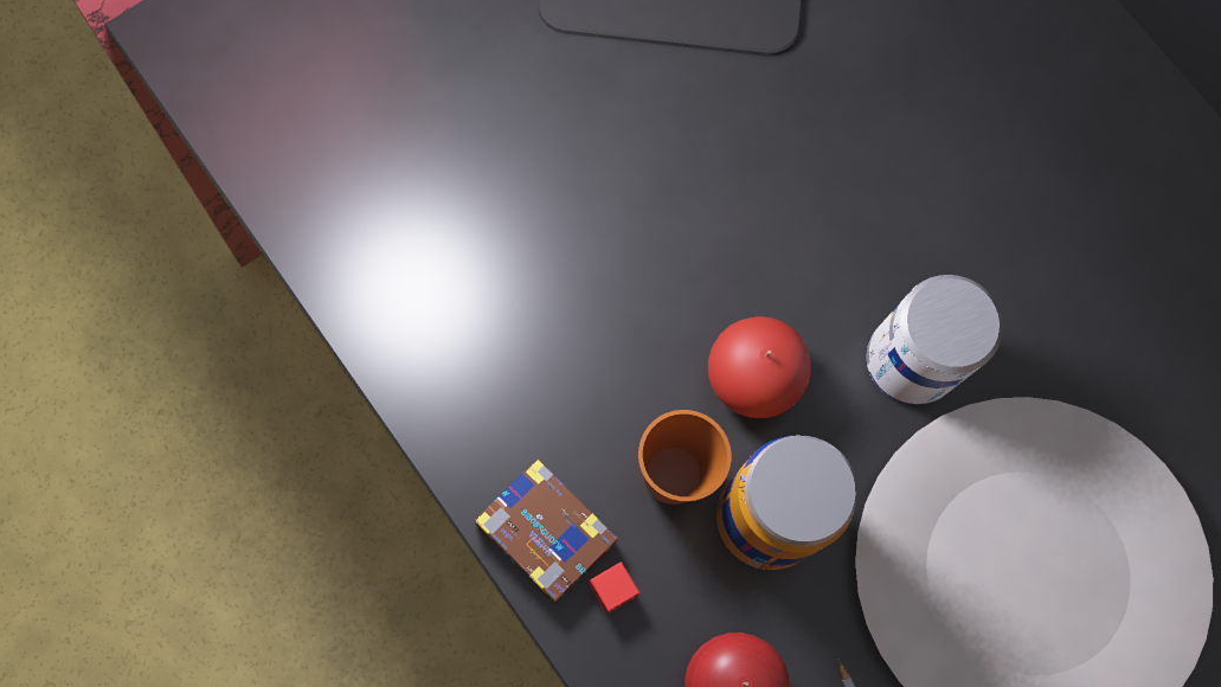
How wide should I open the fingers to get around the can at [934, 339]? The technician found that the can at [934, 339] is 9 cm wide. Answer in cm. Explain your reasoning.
Real span = 9.0 cm, as given
So the width is 9.0 cm.
